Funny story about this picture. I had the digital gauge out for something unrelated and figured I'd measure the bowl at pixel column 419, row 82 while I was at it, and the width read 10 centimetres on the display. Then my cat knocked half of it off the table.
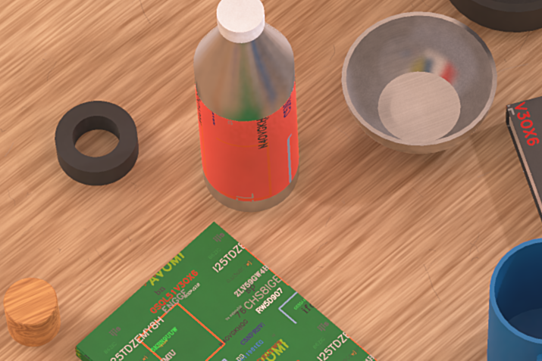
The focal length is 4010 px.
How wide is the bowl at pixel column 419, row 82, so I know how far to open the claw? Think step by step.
Real span = 10.0 cm, as given
No estimate is needed, so the answer is 10.0 cm.
